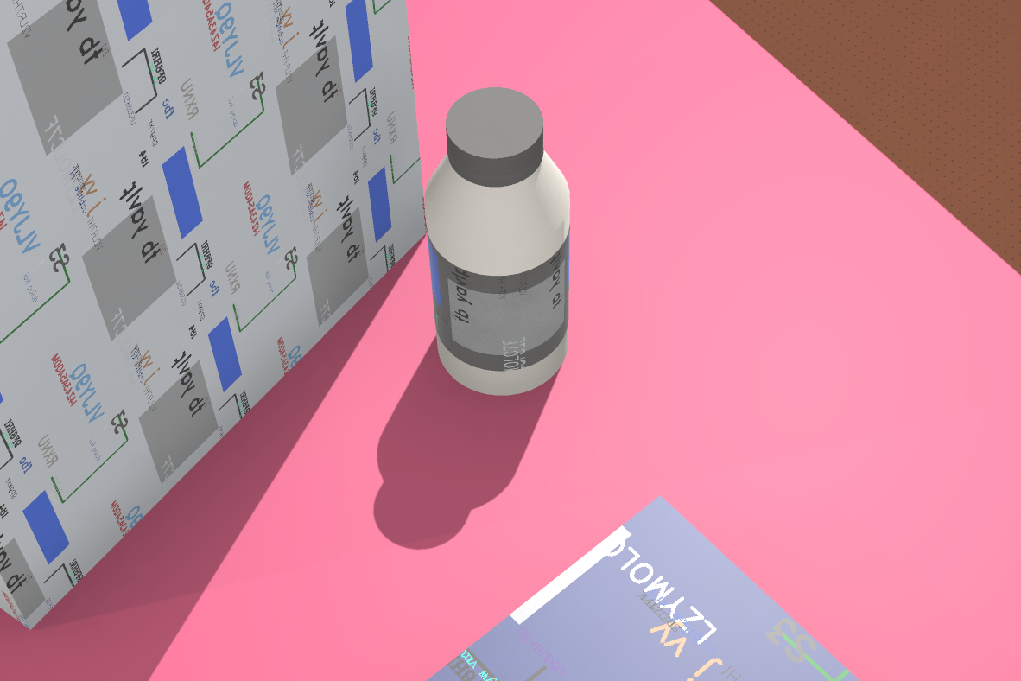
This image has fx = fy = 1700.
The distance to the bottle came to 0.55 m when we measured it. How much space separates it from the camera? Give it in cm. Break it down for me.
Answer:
Distance ≈ 55.0 cm (as stated)
Answer: 55.0 cm
